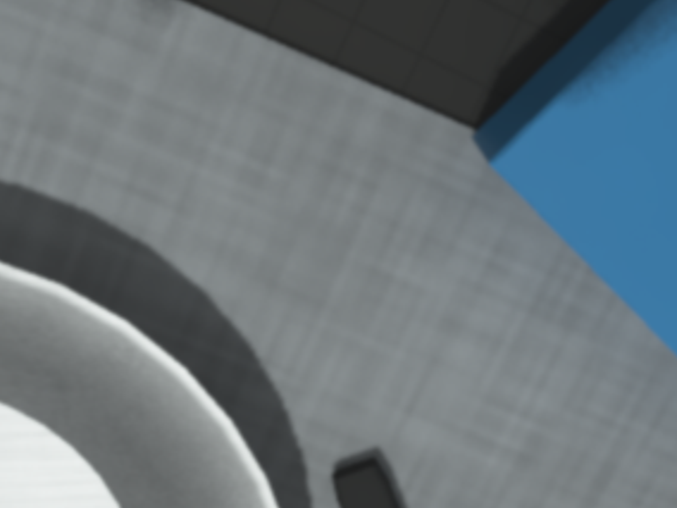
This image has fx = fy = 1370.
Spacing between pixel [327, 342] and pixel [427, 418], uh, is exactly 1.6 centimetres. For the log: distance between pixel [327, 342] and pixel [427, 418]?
1.6 centimetres
